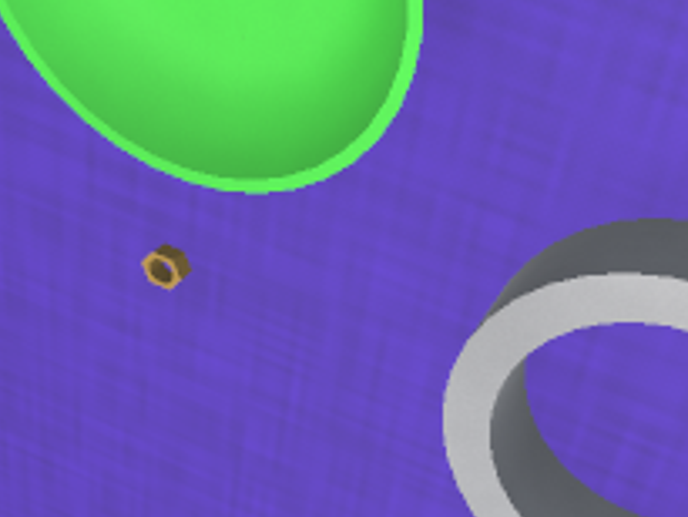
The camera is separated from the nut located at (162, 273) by 28cm.
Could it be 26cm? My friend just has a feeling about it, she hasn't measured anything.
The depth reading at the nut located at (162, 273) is 28cm.
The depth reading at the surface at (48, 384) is 33cm.
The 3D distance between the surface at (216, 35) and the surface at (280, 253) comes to 6cm.
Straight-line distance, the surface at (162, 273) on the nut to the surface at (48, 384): 7cm.
